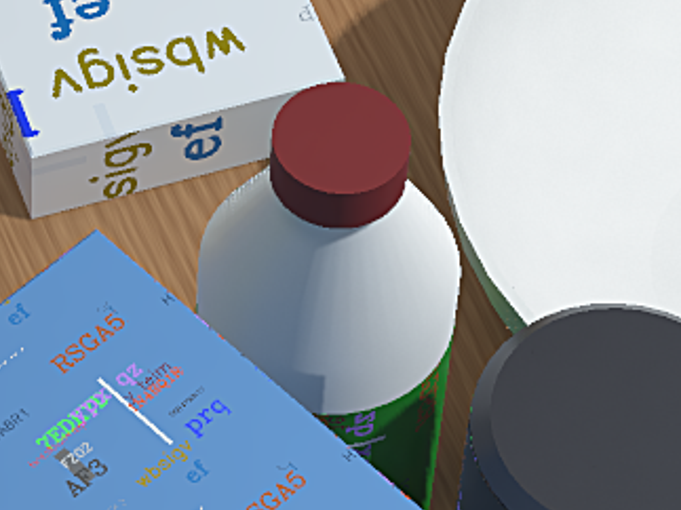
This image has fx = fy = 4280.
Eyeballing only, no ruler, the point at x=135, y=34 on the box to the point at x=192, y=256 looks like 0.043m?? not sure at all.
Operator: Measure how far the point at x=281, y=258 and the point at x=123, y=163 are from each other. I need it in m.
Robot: 0.165m
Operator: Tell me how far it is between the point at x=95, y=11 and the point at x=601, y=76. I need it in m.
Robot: 0.132m
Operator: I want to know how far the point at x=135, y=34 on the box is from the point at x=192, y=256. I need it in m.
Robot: 0.059m
